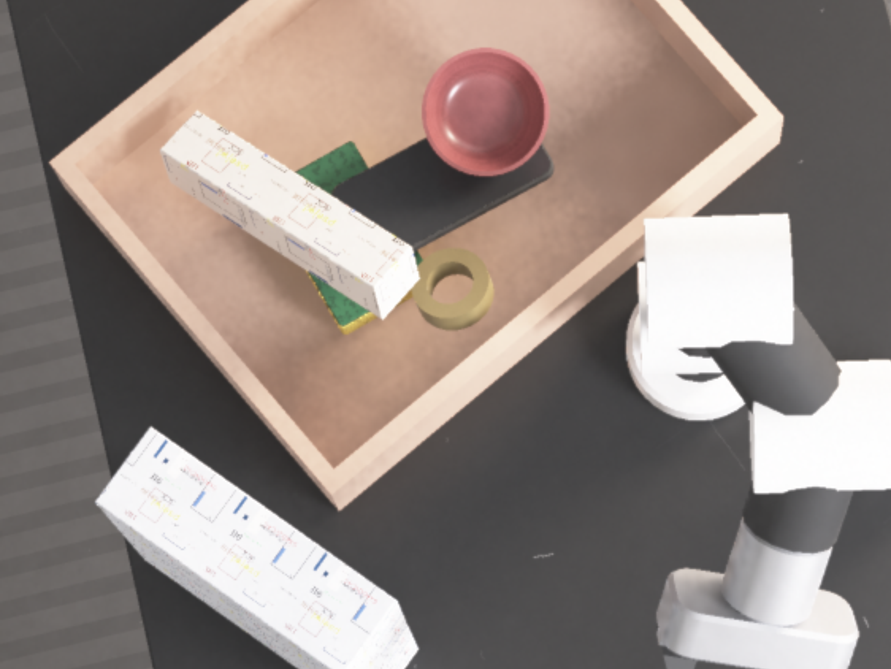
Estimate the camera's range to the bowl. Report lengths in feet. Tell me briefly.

The camera sees the bowl at a depth of 9 feet.

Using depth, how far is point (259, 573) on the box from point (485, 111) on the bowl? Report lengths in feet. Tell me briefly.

Between point (259, 573) on the box and point (485, 111) on the bowl, the distance is 1.4 feet.

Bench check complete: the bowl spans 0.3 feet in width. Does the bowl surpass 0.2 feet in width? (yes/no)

yes

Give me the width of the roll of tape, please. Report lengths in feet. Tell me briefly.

The width of the roll of tape is 0.2 feet.

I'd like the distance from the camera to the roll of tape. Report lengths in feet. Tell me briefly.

The depth of the roll of tape is 9.5 feet.

